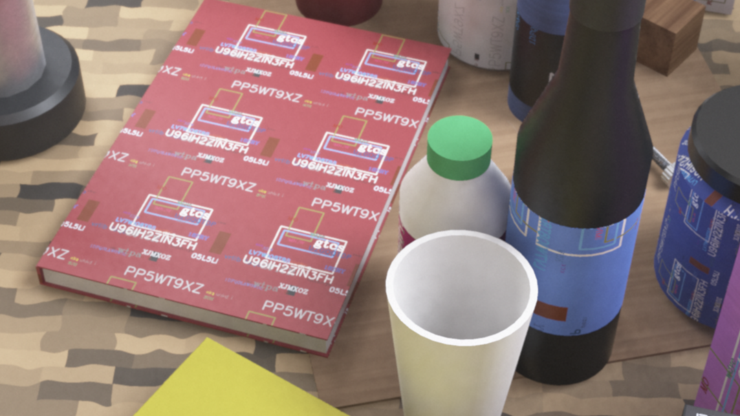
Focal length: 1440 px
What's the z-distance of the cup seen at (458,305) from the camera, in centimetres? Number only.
68.4
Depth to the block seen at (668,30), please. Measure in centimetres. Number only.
85.2
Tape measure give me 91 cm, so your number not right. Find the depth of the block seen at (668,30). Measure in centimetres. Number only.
91
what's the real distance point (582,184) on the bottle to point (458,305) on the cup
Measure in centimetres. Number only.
11
